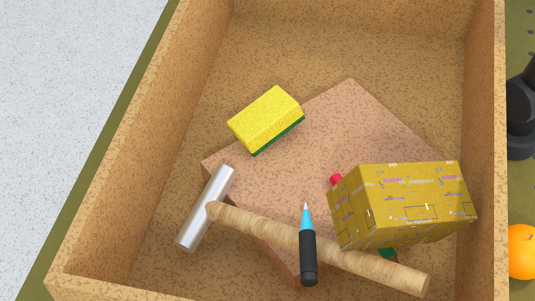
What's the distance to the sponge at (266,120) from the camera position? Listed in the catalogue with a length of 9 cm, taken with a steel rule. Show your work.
Physical size = 9.0 cm (as stated)
Edge pixels: (239, 140), (294, 99)
Size in pixels = √((294 - 239)² + (140 - 99)²) = 69 px
Focal length ≈ 620 px
Depth = focal length × physical size / size in pixels = 620 × 9.0 / 69 = 80.9 cm
